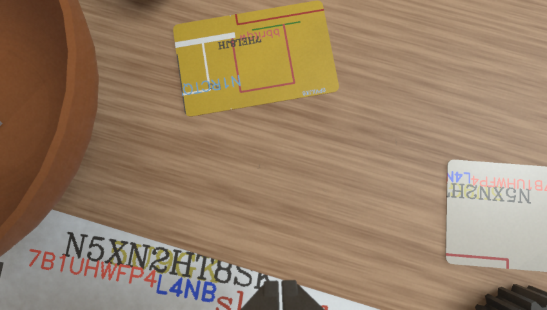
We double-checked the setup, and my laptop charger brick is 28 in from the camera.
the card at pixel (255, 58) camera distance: 6.8 in
